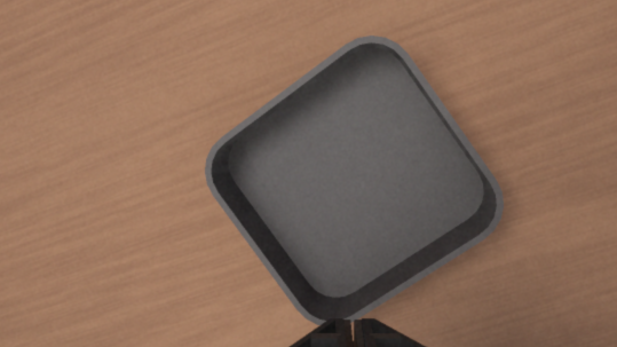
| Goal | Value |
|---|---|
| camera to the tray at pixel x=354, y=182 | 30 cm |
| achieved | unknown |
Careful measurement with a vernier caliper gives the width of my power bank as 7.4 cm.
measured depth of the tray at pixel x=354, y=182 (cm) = 25.7
